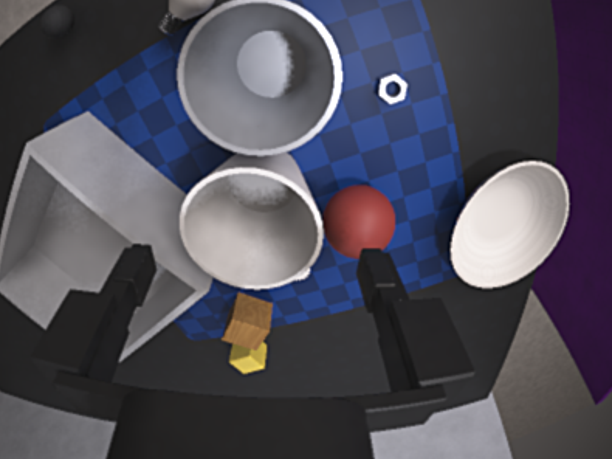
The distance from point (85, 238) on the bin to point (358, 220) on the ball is 28 centimeters.
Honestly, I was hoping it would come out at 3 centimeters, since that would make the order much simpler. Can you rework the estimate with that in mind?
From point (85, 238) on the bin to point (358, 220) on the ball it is 28 centimeters.
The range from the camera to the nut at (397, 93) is 22 centimeters.
